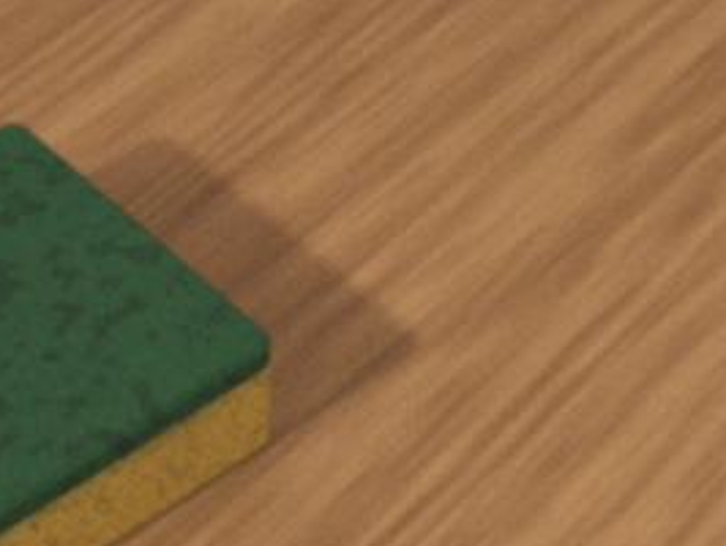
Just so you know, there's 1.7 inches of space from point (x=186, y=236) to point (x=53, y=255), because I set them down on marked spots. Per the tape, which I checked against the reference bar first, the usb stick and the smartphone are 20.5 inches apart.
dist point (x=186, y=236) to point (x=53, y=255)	1.7 inches.
